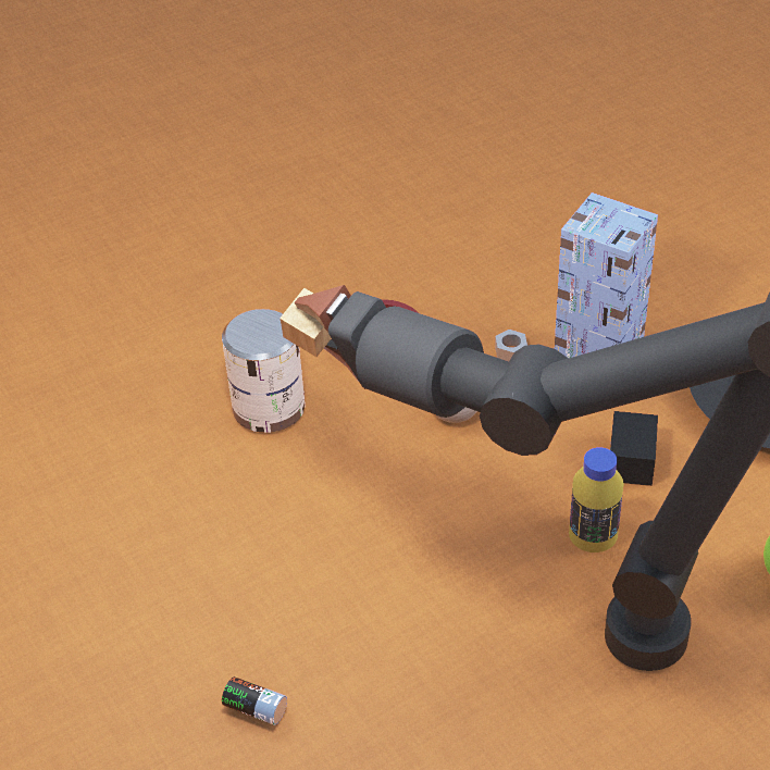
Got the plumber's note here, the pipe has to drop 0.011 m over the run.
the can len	0.13 m
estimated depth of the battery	1.29 m
